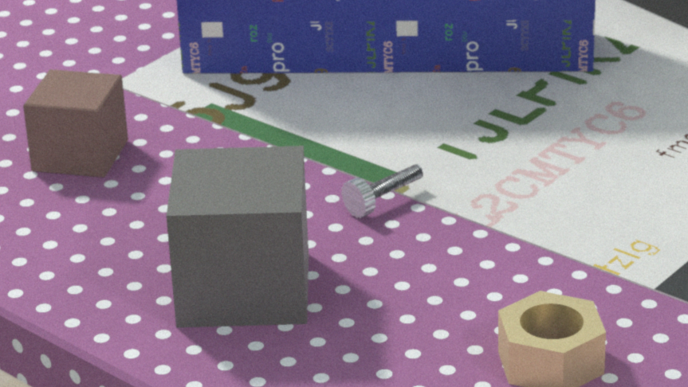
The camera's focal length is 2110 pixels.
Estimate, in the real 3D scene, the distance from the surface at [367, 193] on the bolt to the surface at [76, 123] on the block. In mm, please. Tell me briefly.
The distance is about 118mm.

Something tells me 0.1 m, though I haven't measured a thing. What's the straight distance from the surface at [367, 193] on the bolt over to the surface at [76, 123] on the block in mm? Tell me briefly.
They're about 118mm apart.

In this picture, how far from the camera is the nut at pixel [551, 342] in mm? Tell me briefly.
682mm, roughly.

